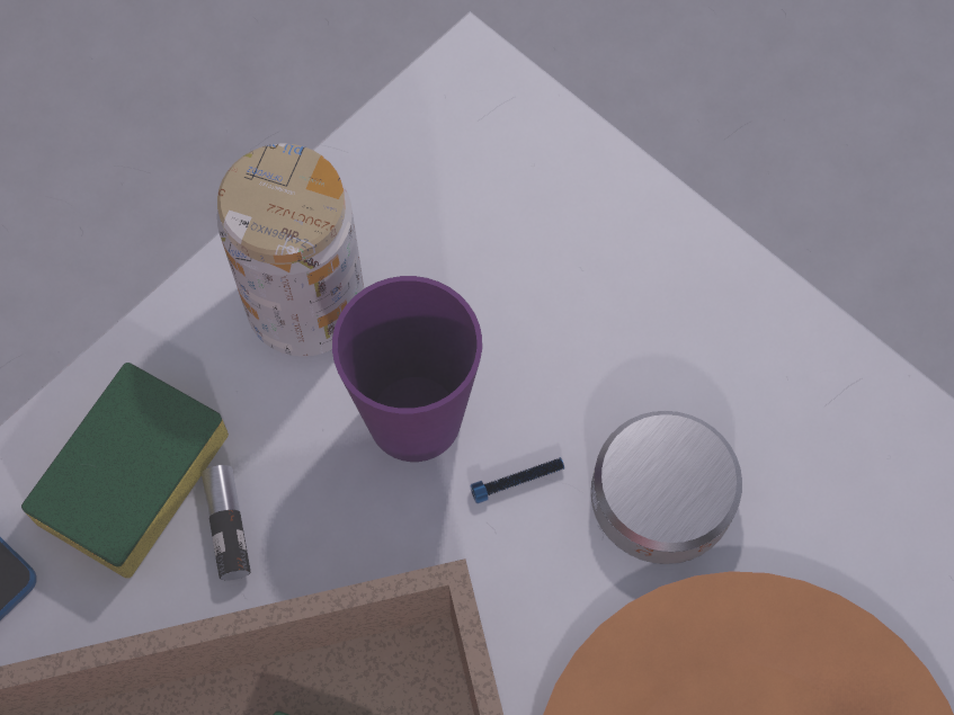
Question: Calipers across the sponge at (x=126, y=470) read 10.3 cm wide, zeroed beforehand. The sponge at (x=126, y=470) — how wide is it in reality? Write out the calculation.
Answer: Real span ≈ 10.3 cm (your figure)
There's nothing to calculate: the width is 10.3 cm.
